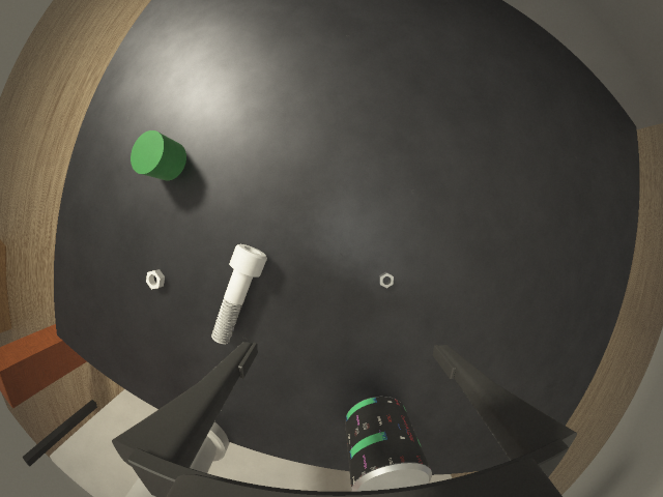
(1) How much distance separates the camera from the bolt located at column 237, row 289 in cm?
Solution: The depth is 22.1 cm.
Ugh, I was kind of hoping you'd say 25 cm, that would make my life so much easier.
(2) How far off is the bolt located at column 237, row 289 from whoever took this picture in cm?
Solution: The camera is 22.1 cm from the bolt located at column 237, row 289.
